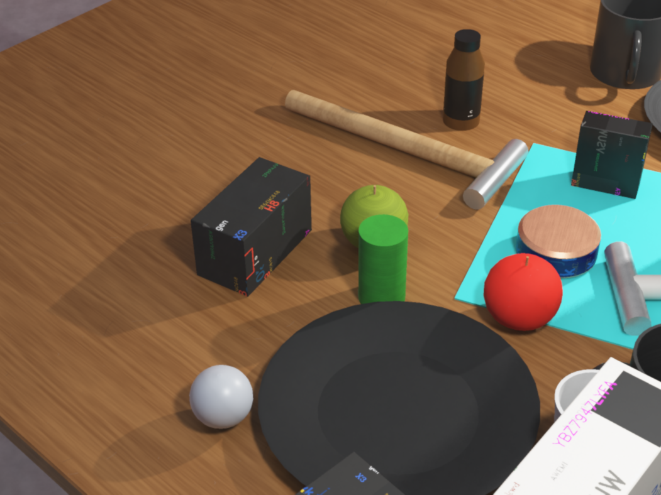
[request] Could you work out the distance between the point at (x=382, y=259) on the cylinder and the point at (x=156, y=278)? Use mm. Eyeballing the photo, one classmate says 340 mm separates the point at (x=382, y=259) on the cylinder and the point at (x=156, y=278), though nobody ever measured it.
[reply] 248 mm
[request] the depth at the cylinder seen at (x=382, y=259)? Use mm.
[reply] 1107 mm
